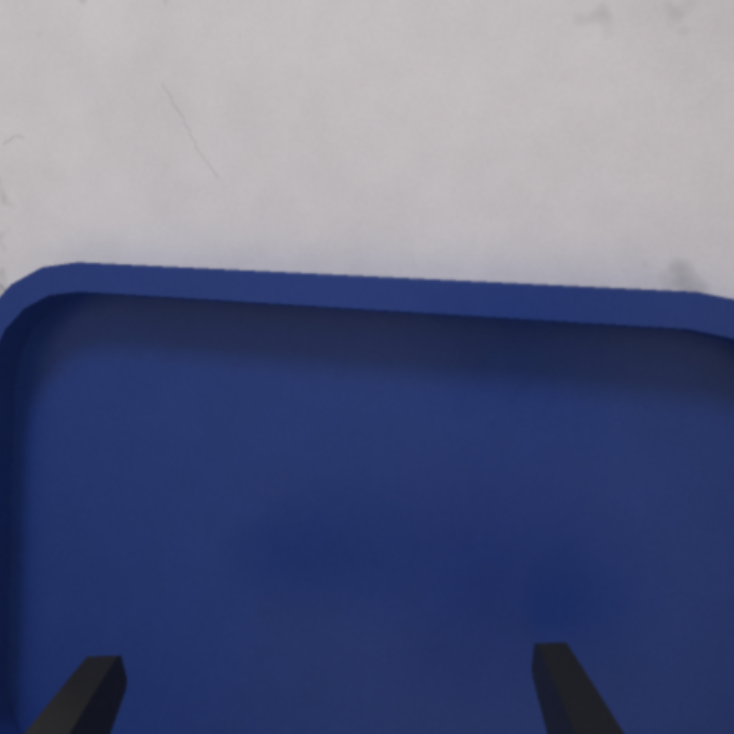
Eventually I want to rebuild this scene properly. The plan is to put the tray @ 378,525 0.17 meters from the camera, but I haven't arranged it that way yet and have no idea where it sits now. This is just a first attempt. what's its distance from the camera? about 0.142 meters
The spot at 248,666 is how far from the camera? about 0.152 meters
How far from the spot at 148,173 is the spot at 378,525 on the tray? about 0.114 meters
